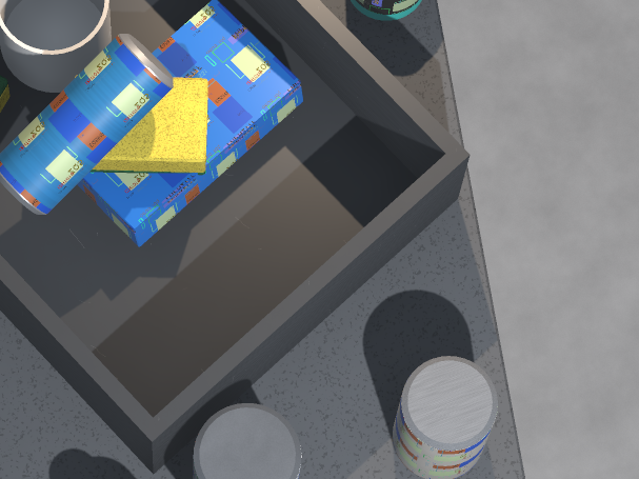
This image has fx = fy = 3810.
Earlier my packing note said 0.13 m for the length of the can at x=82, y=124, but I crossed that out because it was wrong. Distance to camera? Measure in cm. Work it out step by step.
Physical span ≈ 13.7 cm
Edges: (12, 194), (152, 54)
Apparent span = sqrt((152 - 12)^2 + (194 - 54)^2) = 198 px
Distance = focal length * physical span / apparent span = 3810 * 13.7 / 198 = 263.6 cm
